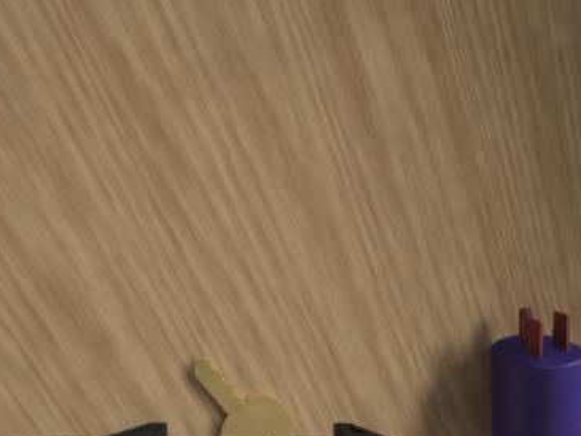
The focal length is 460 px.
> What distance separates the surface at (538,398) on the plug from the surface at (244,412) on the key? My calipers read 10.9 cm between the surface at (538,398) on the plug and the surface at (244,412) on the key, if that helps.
10.9 cm
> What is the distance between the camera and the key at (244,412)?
15.7 cm
